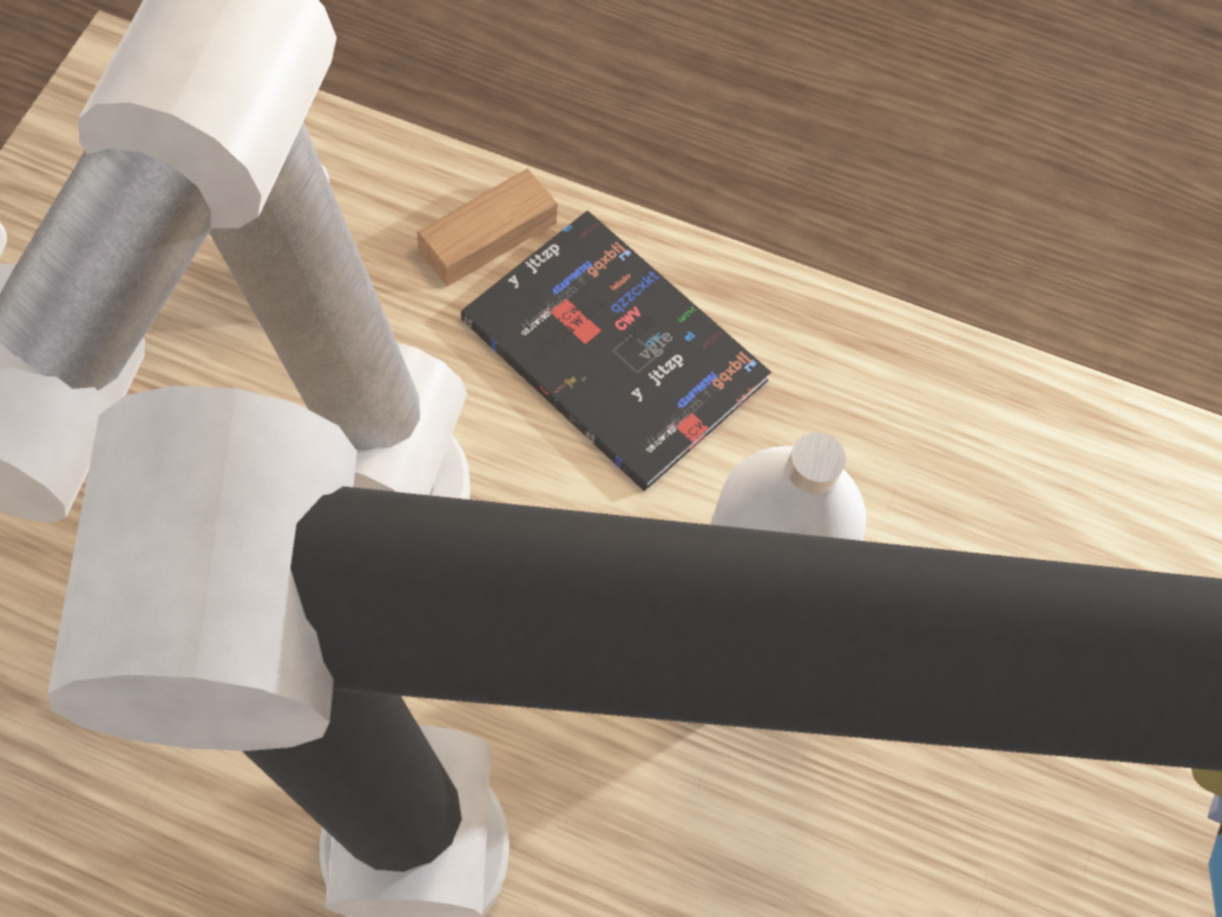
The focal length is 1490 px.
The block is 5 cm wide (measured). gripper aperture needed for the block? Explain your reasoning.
True span = 5.0 cm (as stated)
There's nothing to calculate: the width is 5.0 cm.
